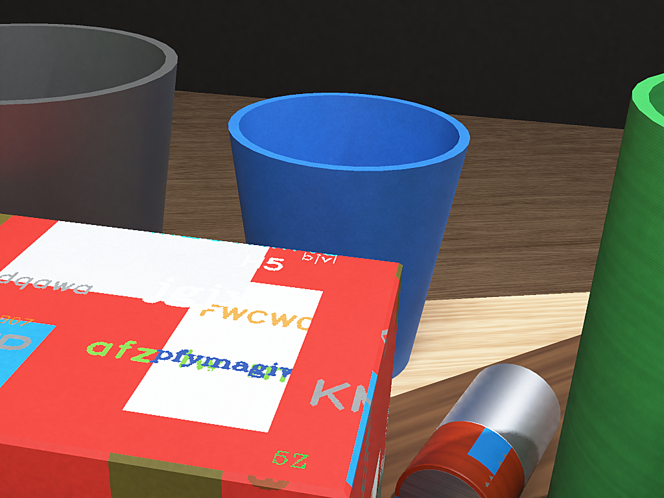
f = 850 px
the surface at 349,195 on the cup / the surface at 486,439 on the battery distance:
7 cm
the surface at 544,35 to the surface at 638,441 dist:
296.8 cm
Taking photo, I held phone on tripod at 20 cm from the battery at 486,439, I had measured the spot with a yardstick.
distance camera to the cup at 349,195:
21.8 cm
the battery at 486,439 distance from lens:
20 cm
